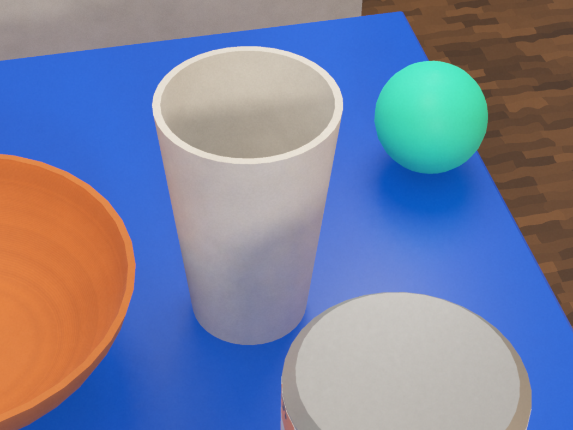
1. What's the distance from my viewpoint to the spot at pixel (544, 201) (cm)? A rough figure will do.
Approximately 167 cm.
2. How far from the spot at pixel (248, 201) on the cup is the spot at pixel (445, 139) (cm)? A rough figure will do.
Approximately 15 cm.
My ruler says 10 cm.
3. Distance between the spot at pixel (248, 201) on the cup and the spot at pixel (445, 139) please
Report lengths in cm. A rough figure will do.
10 cm.
